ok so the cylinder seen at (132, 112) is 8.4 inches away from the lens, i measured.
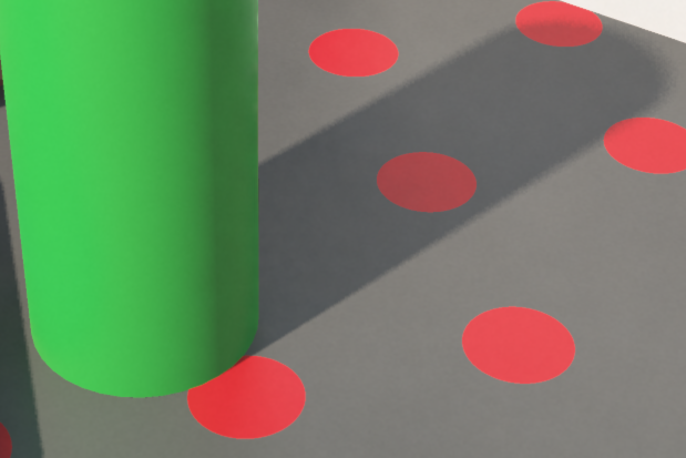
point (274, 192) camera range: 11.2 inches
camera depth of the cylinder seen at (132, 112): 8.4 inches
